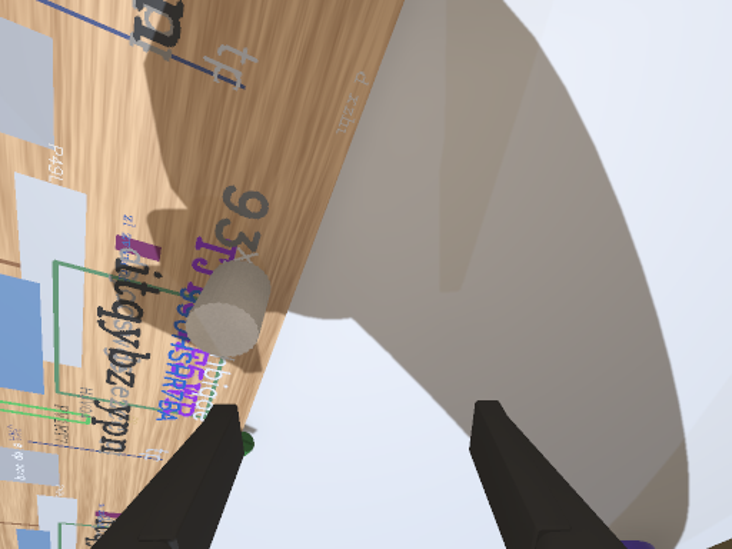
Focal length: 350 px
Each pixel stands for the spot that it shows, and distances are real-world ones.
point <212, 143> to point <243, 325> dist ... 4.9 centimeters
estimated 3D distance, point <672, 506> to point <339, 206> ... 31.3 centimeters
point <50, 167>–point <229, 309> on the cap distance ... 6 centimeters
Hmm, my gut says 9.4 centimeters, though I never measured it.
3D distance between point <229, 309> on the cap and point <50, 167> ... 6 centimeters
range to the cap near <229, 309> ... 9.3 centimeters
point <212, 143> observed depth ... 9.3 centimeters
